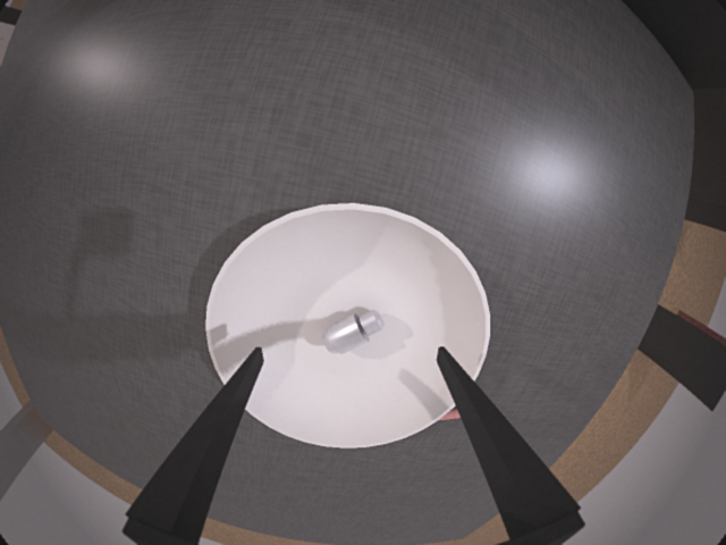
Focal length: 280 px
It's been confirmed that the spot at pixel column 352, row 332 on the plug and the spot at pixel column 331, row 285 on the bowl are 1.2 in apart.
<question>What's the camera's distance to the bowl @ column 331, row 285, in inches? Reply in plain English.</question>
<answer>Measured from the camera, the bowl @ column 331, row 285 is 6.5 in away.</answer>
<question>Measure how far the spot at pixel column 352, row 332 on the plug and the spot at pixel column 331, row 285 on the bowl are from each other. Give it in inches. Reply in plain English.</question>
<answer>A string stretched from the spot at pixel column 352, row 332 on the plug to the spot at pixel column 331, row 285 on the bowl would measure 1.2 in.</answer>
